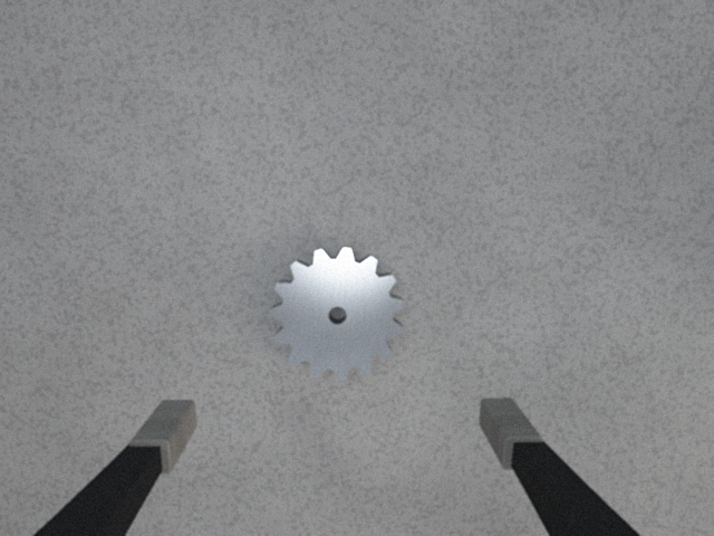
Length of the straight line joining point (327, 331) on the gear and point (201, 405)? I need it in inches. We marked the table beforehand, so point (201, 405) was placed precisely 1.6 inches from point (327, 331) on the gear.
1.6
